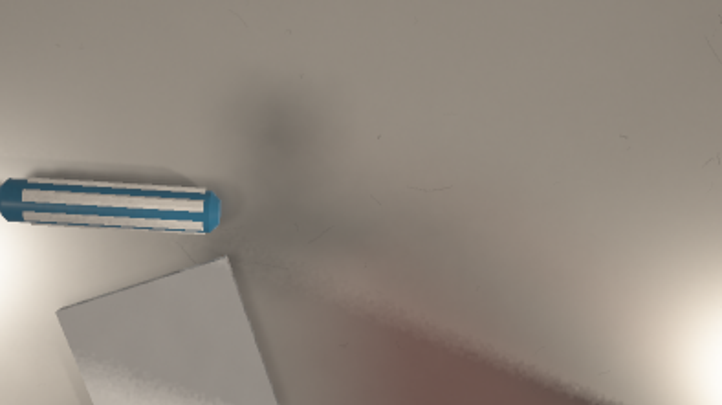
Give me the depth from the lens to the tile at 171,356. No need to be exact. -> 23 cm
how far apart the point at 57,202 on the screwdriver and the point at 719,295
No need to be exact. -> 25 cm
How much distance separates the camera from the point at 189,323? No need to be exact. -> 23 cm
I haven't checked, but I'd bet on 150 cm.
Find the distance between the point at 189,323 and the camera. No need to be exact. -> 23 cm
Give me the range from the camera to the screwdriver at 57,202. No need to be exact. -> 21 cm
